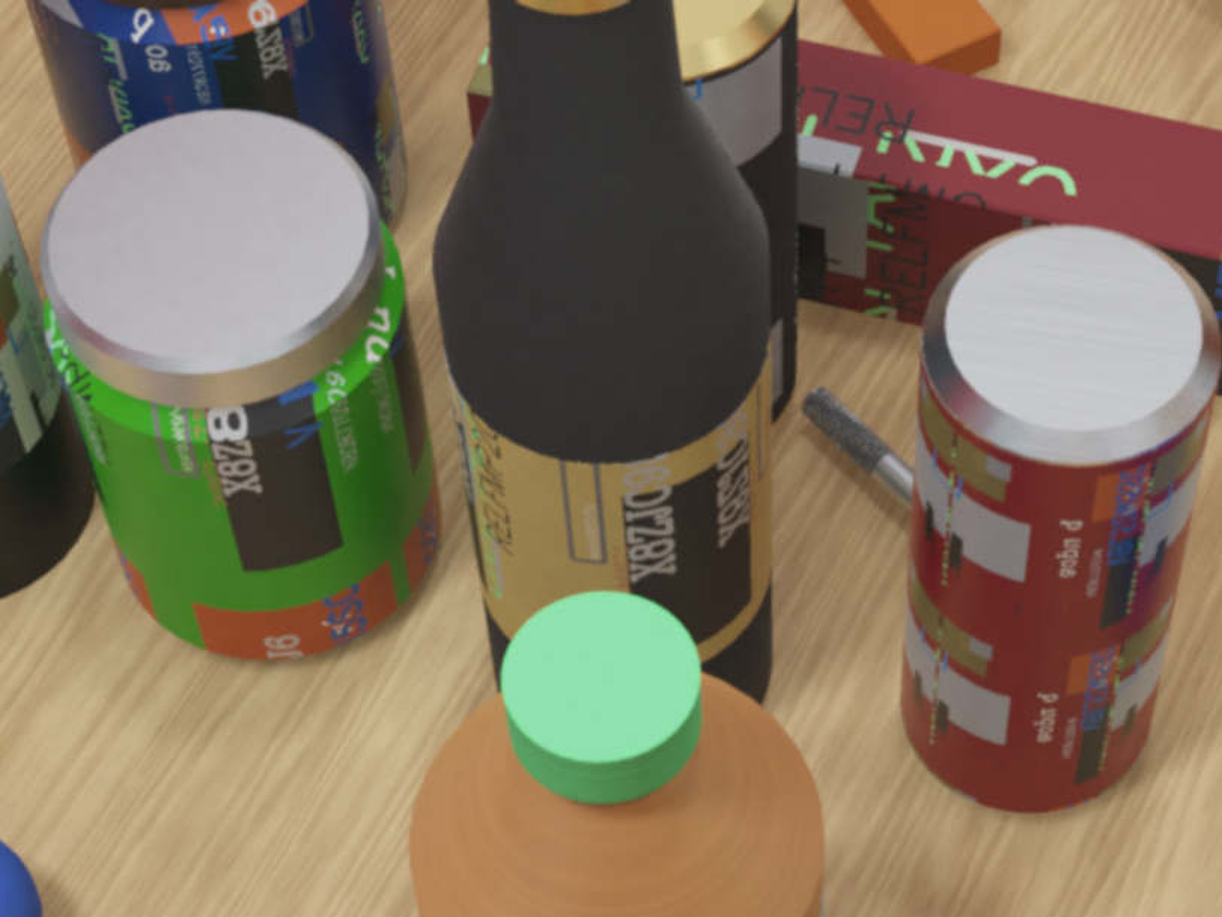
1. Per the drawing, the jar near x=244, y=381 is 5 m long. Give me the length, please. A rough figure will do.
About 5in, going by the photo. Is 5 m a typo?
